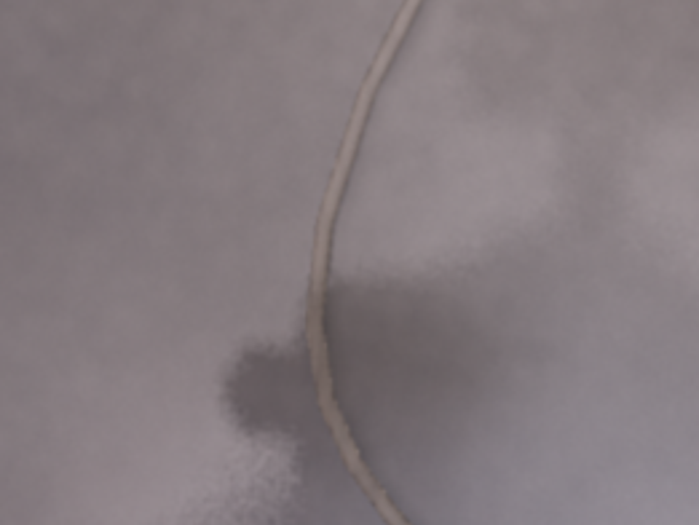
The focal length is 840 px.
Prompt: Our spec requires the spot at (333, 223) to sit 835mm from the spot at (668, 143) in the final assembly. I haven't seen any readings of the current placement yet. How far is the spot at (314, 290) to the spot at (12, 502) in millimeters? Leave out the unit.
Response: 95

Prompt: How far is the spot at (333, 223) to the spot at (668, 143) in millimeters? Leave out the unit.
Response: 83

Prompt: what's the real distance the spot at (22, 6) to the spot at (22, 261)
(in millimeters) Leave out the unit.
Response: 67

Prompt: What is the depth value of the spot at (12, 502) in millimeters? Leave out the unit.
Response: 216

